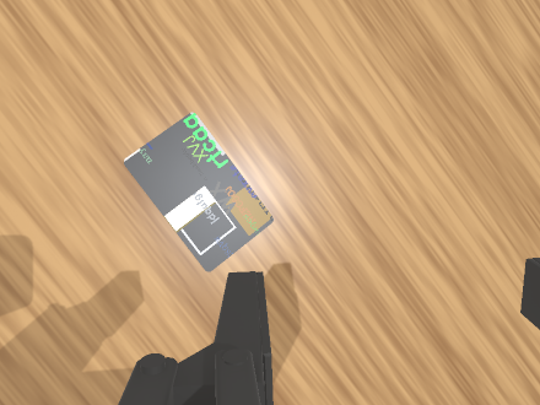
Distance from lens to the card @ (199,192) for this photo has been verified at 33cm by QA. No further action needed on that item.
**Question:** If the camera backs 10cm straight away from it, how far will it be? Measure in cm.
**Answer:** Going by the figure you gave, it's 43cm.

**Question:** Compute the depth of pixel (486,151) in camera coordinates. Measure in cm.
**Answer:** The depth is 39cm.

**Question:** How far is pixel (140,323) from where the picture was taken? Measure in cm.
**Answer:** The camera is 32cm from pixel (140,323).

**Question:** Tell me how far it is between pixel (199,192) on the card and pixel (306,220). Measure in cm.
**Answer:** I get 8cm.

